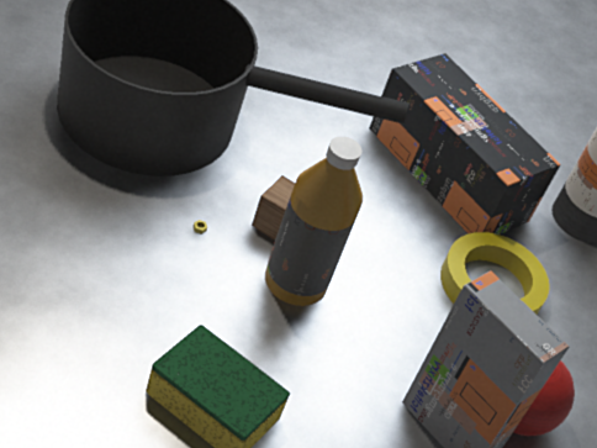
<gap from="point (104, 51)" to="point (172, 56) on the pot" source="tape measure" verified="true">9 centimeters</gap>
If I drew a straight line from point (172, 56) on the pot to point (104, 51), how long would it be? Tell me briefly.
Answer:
I get 9 centimeters.
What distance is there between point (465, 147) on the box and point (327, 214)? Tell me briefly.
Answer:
Straight line: 29 centimeters.
